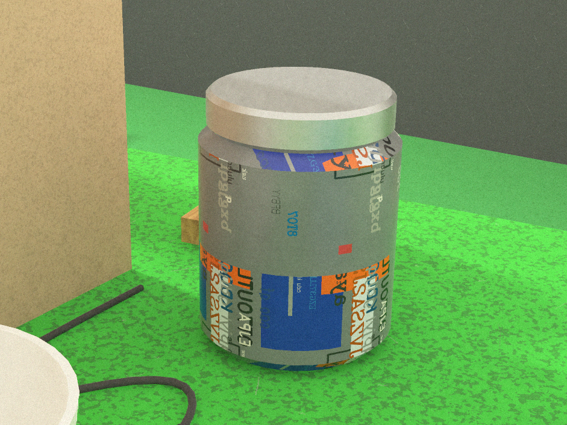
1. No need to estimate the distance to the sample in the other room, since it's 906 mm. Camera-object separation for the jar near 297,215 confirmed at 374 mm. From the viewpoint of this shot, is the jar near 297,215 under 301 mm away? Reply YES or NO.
NO
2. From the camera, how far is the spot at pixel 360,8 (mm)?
That's 3657 mm.
